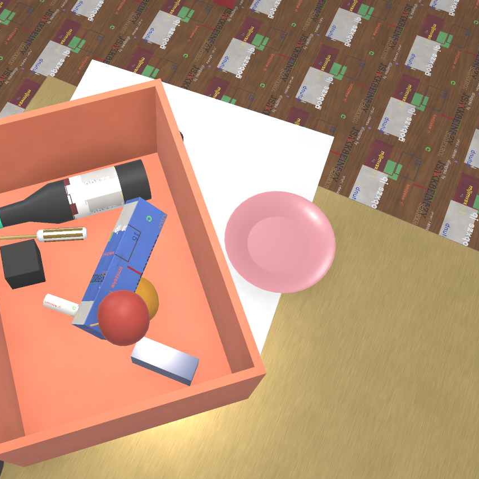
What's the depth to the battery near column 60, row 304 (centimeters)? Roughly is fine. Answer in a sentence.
It's roughly 87 centimeters from the lens.

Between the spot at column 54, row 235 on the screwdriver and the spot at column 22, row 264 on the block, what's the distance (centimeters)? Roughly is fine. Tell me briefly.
7 centimeters or so.

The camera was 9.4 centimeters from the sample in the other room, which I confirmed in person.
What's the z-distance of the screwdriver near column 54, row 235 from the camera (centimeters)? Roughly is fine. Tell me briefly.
About 91 centimeters from the camera.

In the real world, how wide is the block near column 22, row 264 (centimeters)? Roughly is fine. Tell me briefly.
roughly 5 centimeters

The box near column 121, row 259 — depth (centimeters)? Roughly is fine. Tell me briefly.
Approximately 80 centimeters.

